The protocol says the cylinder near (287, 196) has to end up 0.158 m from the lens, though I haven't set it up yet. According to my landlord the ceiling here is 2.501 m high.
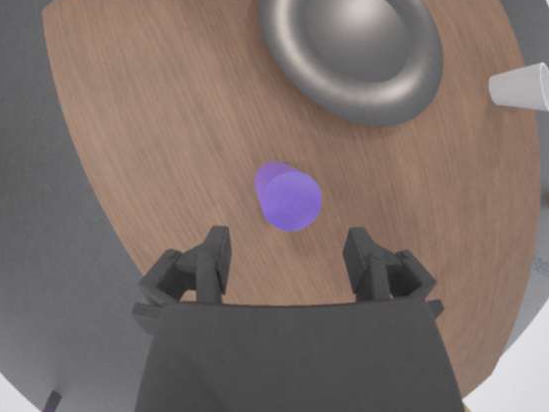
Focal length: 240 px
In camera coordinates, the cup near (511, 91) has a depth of 0.188 m.
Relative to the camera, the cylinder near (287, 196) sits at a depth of 0.149 m.
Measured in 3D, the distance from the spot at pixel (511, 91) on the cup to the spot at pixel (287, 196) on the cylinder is 0.354 m.
